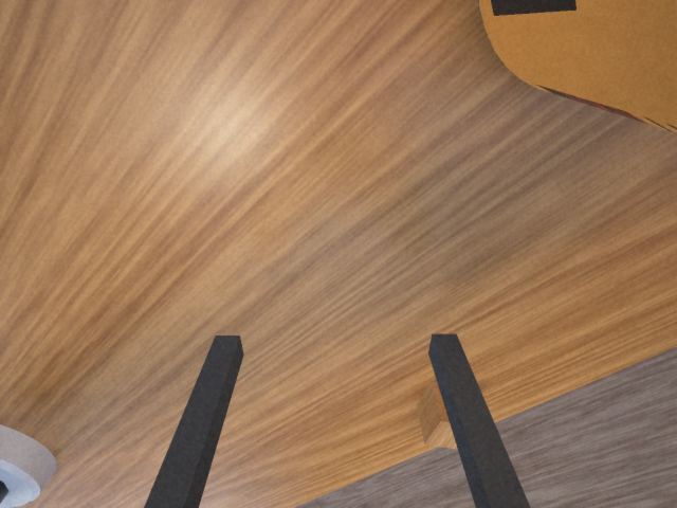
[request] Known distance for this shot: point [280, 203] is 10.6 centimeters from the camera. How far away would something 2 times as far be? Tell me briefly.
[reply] That comes to 21.2 centimeters.
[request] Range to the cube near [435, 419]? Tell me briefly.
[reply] Depth: 14.2 centimeters.
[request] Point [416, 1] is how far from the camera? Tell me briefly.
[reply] 7.8 centimeters.
